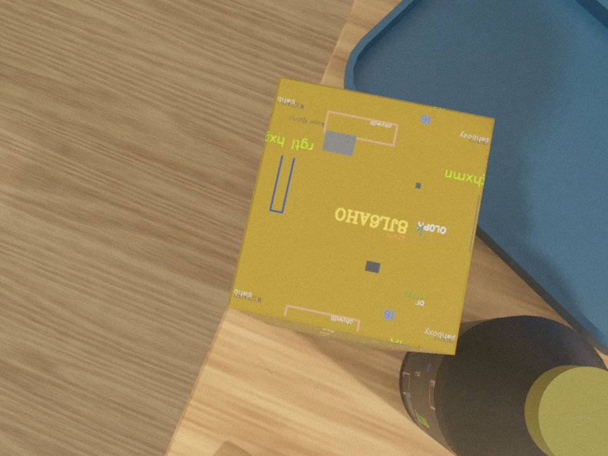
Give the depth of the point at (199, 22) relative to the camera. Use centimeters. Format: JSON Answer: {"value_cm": 119.4}
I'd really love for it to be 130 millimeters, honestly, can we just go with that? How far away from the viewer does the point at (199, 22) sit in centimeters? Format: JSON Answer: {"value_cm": 119.4}
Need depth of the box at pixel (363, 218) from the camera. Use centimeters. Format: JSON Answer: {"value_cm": 19.3}
